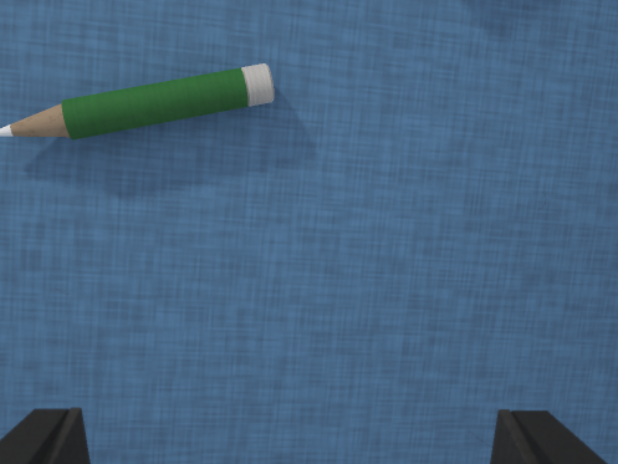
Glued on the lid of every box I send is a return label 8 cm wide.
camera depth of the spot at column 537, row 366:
33 cm.
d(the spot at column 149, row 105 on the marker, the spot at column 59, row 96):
5 cm.
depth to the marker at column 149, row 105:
24 cm.
